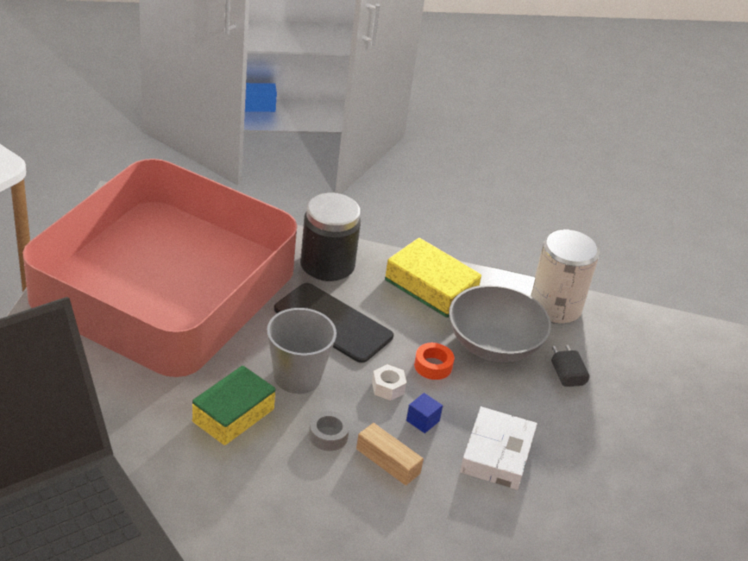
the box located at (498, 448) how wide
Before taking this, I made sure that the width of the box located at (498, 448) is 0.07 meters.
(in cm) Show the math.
Actual size = 7.0 cm (as stated)
Answer: 7.0 cm
